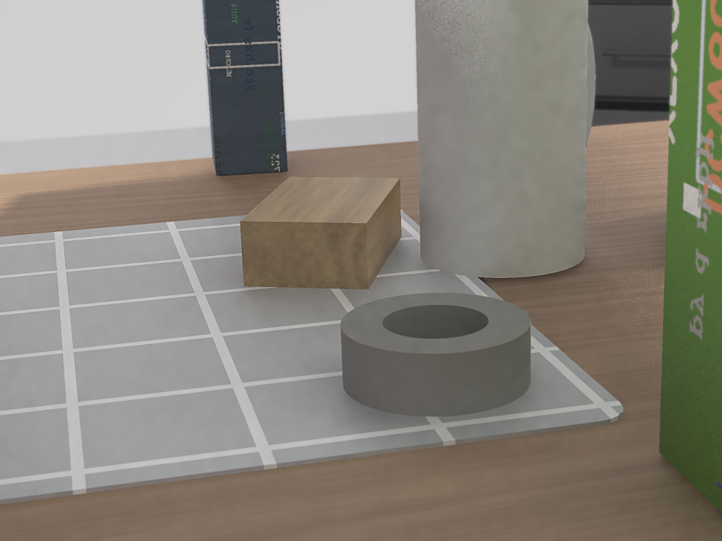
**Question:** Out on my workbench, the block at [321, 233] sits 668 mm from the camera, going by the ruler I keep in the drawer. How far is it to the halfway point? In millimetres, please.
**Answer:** 334 mm.

